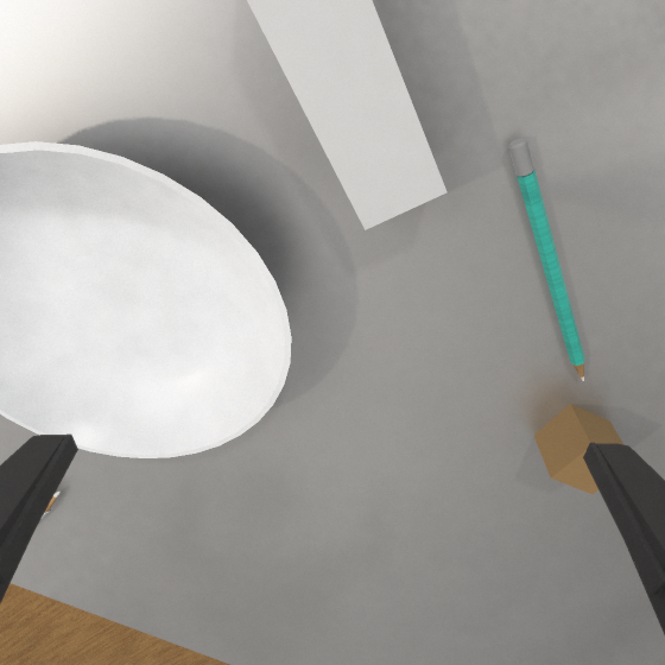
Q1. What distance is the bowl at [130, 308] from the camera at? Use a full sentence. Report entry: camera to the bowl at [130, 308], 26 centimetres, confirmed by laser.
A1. The bowl at [130, 308] is at a depth of 26 centimetres.

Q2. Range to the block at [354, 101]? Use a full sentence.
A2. The scene depth at the block at [354, 101] is 17.3 centimetres.

